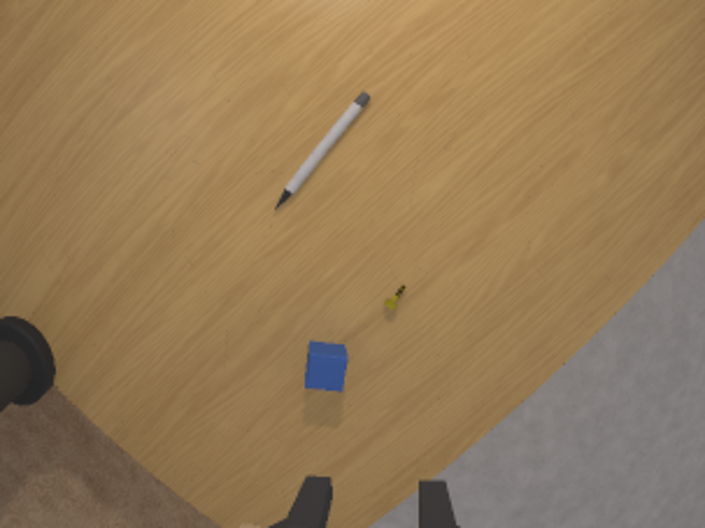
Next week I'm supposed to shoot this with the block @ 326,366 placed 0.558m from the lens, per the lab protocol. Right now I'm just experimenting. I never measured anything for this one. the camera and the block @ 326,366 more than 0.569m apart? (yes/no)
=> no
